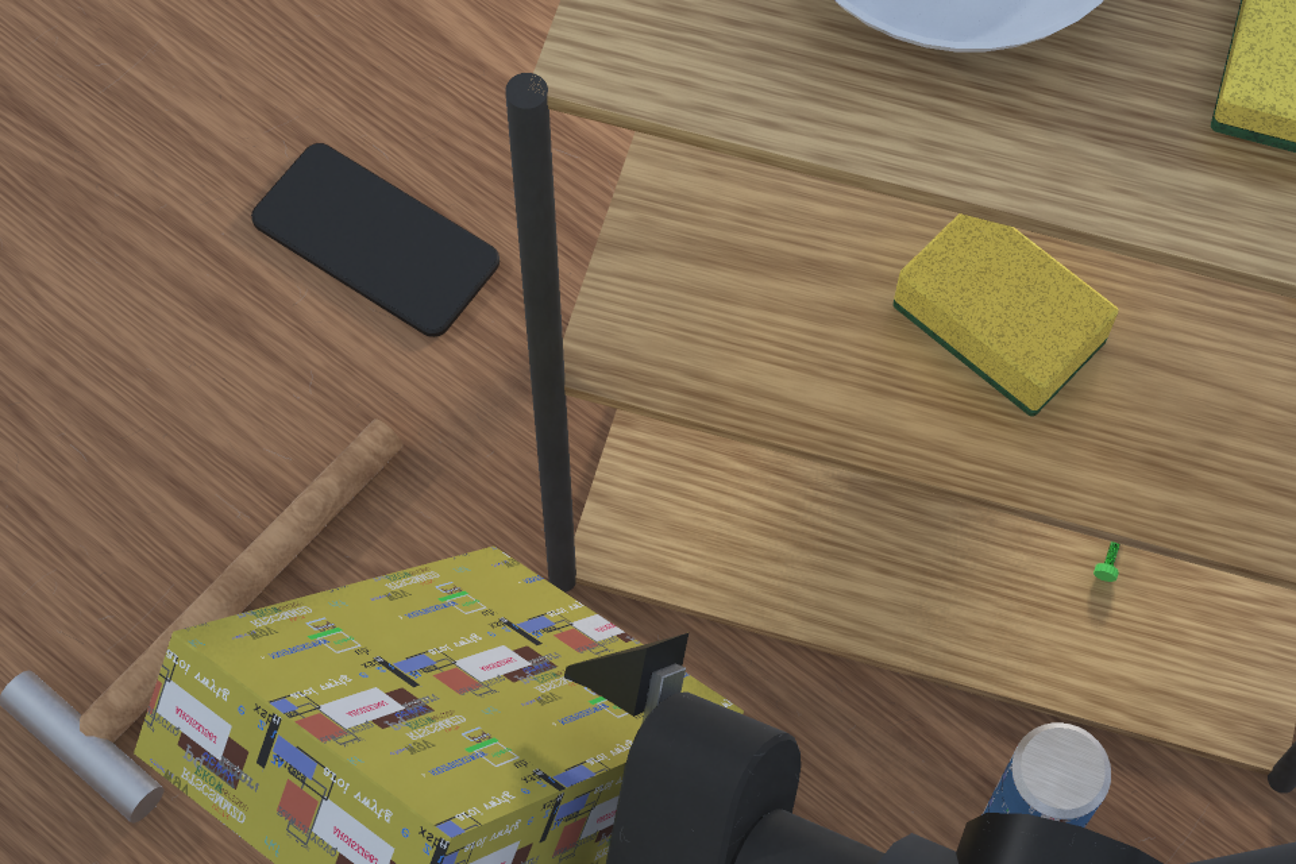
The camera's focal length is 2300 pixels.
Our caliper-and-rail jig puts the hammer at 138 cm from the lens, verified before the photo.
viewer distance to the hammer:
138 cm
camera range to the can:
123 cm
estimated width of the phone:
8 cm
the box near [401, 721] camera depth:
94 cm
